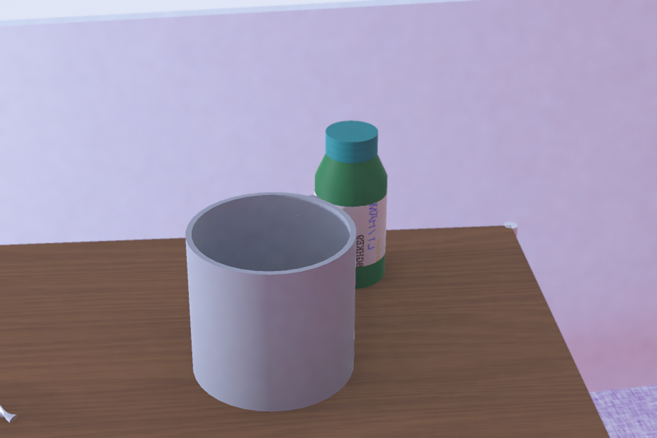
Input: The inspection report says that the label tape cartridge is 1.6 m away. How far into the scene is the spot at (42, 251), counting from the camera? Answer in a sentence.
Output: Measured from the camera, the spot at (42, 251) is 0.75 m away.
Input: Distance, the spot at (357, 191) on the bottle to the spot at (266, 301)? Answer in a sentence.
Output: Between the spot at (357, 191) on the bottle and the spot at (266, 301), the distance is 0.13 m.
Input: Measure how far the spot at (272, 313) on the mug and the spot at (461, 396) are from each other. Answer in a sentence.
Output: The Euclidean distance from the spot at (272, 313) on the mug to the spot at (461, 396) measures 0.11 m.
